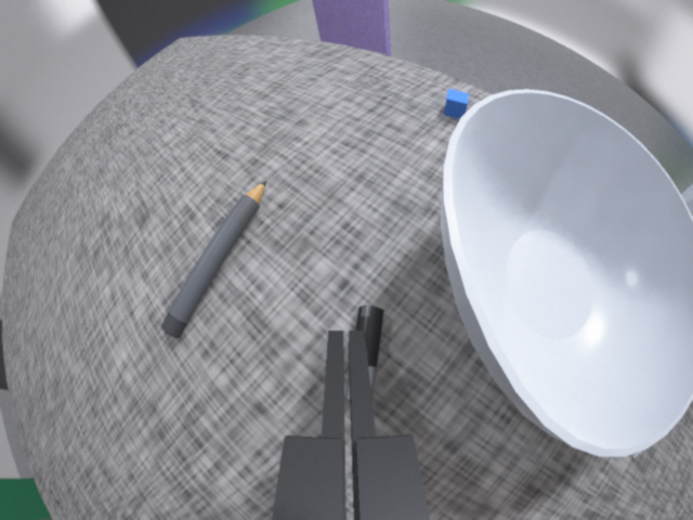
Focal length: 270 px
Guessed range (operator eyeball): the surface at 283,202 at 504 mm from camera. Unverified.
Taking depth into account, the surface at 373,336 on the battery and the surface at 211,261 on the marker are 113 mm apart.
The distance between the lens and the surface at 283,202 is 190 mm.
